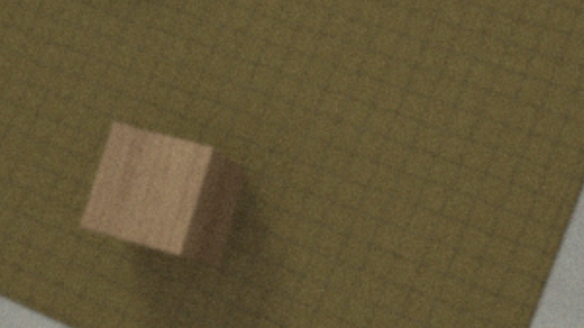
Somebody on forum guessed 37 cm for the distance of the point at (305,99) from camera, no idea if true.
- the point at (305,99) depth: 35 cm
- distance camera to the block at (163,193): 31 cm
